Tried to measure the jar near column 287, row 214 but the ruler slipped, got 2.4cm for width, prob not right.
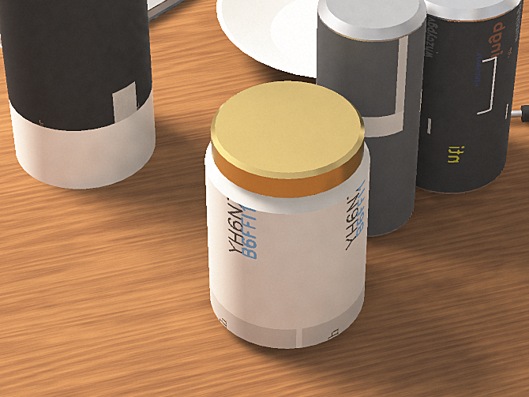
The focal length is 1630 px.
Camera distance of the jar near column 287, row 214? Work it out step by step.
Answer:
Physical size ≈ 7.4 cm
Opposite edges: (207, 215), (367, 215)
Size in the image = 367 − 207 = 160 px
Distance from the camera = focal length × physical size / size in the image = 1630 × 7.4 / 160 = 75.4 cm
